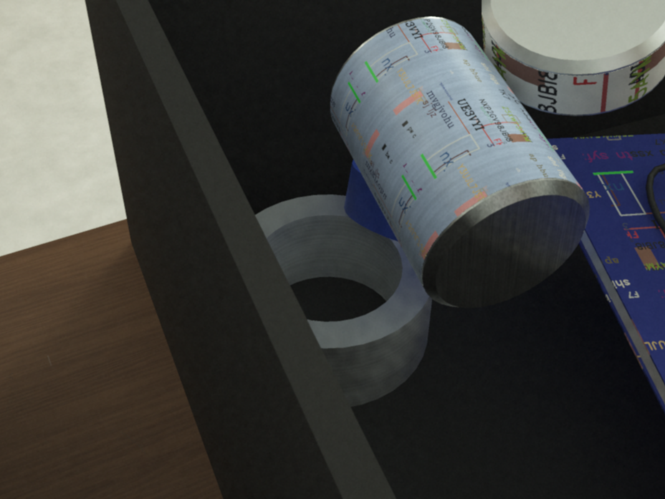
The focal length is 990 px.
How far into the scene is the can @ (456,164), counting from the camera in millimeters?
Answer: 375 millimeters.
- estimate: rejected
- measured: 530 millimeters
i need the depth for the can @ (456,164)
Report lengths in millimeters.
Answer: 530 millimeters.
